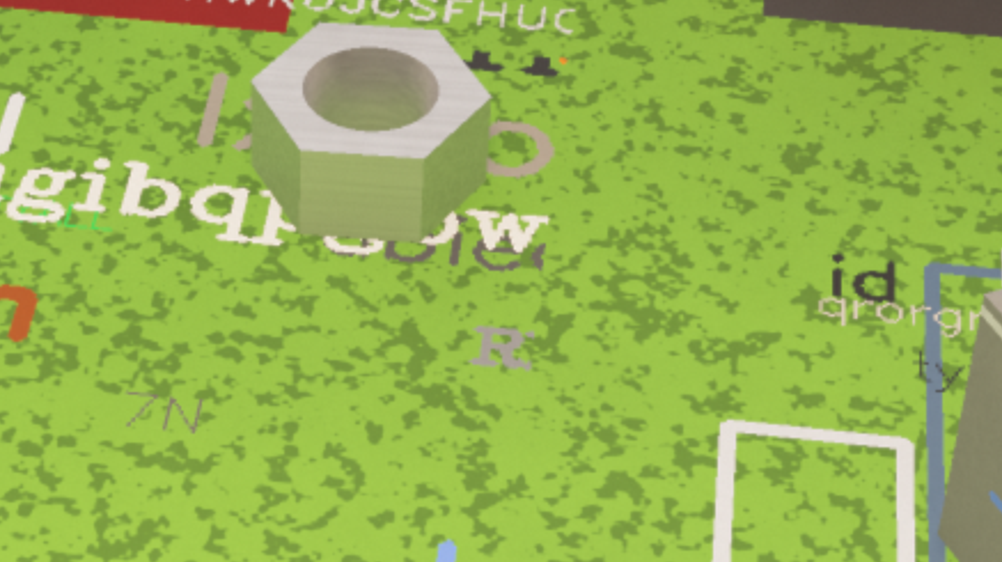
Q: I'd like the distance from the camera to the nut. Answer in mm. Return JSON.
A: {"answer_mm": 388}
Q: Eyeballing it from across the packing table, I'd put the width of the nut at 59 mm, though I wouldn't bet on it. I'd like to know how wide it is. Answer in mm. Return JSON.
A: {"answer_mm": 29}
